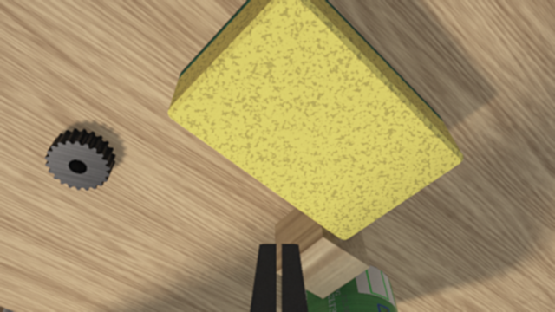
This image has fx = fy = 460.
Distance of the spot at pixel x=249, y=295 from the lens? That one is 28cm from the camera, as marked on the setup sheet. 28cm
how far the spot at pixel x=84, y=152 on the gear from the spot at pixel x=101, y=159 approximately 0.8cm
